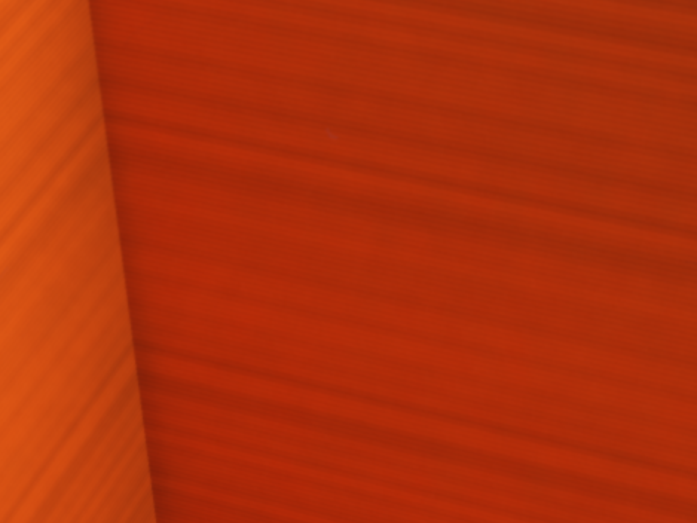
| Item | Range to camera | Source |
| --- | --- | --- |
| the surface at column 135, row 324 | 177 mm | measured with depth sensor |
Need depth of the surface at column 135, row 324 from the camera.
177 mm.

